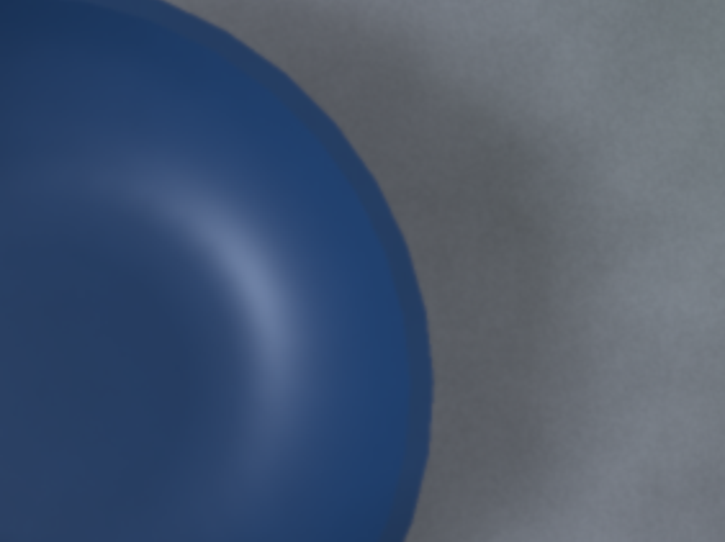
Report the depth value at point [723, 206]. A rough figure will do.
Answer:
approximately 17 cm
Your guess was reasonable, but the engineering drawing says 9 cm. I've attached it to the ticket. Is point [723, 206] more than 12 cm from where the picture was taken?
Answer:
no
